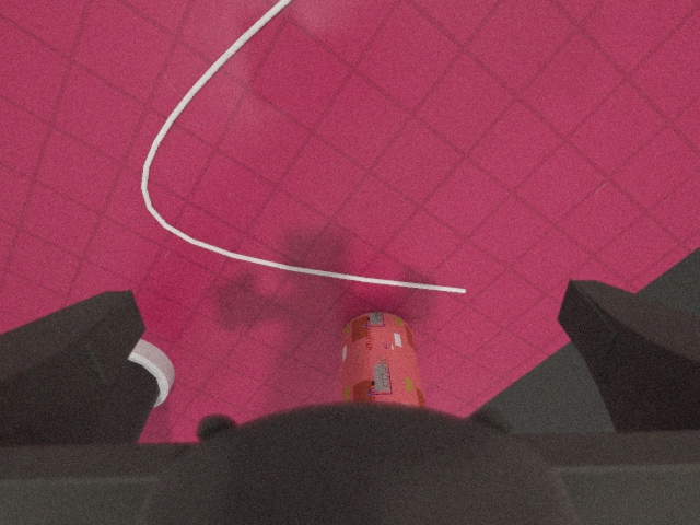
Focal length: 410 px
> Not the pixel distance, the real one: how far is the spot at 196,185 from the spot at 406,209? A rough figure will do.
0.16 m
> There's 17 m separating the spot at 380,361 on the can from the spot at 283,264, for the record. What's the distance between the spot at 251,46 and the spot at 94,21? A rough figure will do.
0.09 m
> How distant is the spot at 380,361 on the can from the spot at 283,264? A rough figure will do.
About 0.11 m, going by the photo. Is 17 m a typo?
